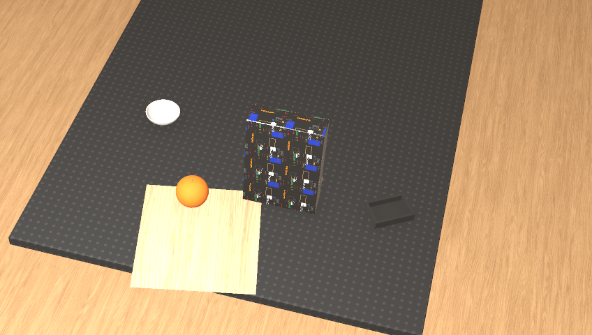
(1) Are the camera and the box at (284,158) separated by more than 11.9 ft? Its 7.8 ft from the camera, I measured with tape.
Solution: no
